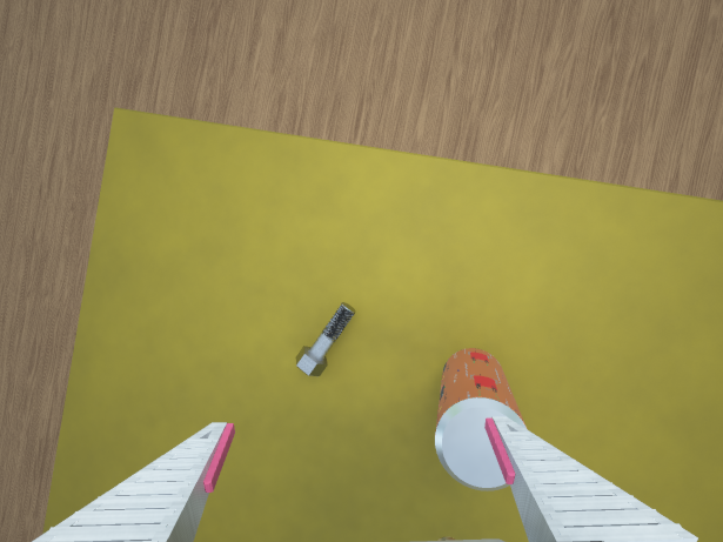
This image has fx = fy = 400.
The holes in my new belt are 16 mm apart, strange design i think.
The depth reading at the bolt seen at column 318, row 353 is 366 mm.
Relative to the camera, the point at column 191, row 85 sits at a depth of 1131 mm.
